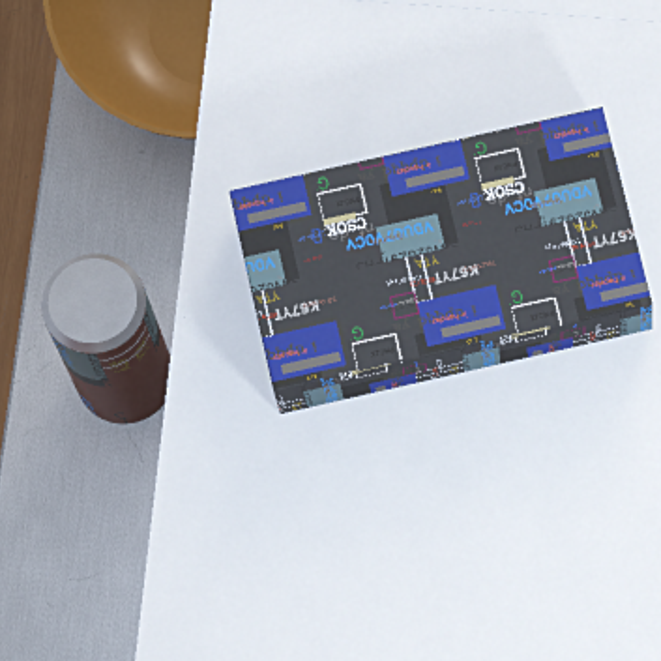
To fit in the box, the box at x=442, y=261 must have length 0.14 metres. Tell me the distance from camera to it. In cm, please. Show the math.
Physical span ≈ 17.4 cm
Edges: (253, 302), (629, 218)
Span in pixels = √((629 - 253)² + (302 - 218)²) = 385 px
Focal length ≈ 3790 px
Depth = focal length × physical span / span in pixels = 3790 × 17.4 / 385 = 171.3 cm
